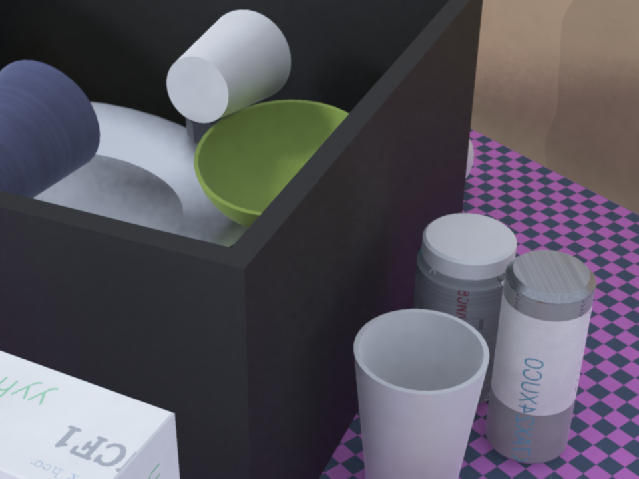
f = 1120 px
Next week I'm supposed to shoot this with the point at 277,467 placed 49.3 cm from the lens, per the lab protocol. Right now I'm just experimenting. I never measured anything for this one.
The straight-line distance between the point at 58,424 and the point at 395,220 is 34.2 cm.
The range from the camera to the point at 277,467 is 61.6 cm.
